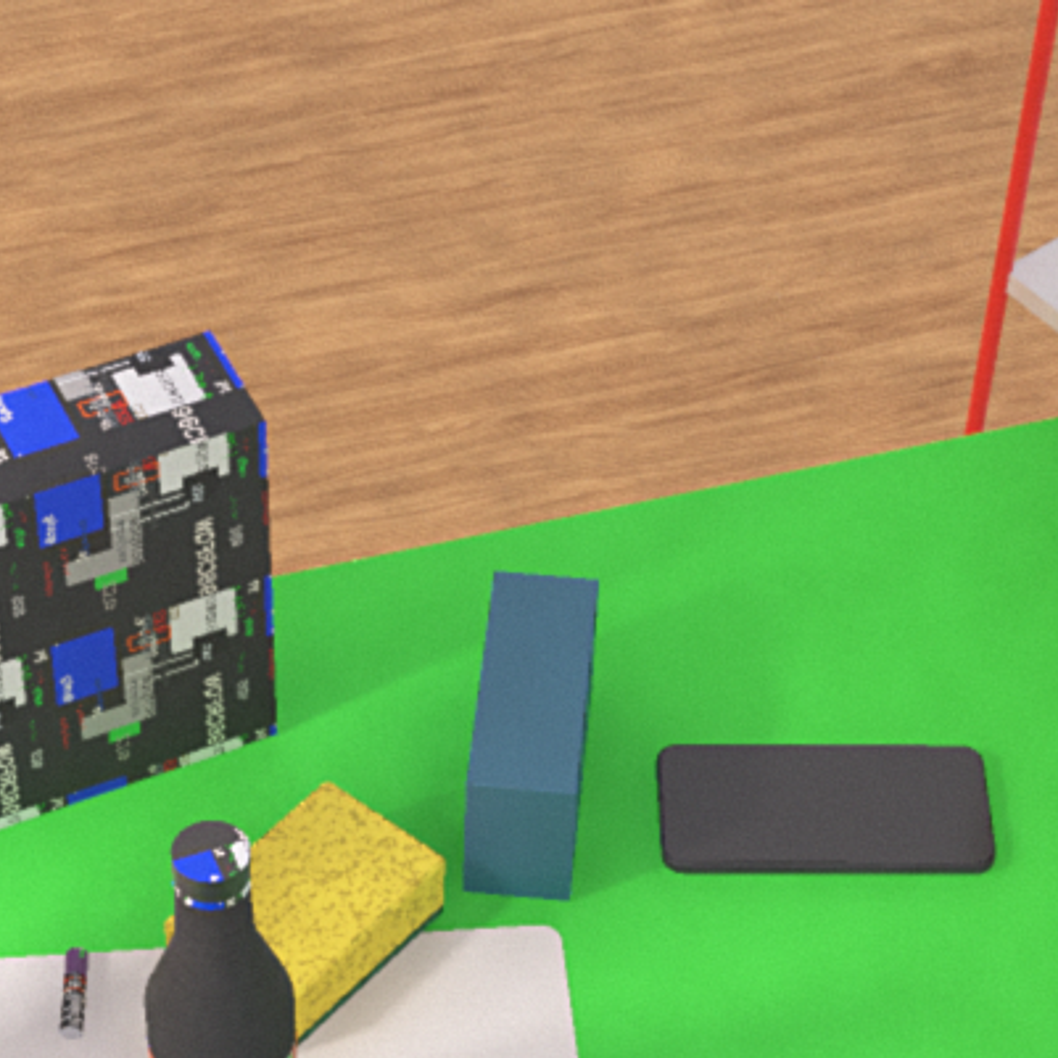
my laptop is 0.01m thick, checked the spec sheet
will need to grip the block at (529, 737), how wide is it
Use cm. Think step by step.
Distance ≈ 155.7 cm
Edge pixels: (474, 729), (584, 741)
Size in the image = √((584 − 474)² + (741 − 729)²) = 111 px
Focal length ≈ 3500 px
True size = distance × size in the image ÷ focal length = 155.7 × 111 ÷ 3500 = 4.9 cm
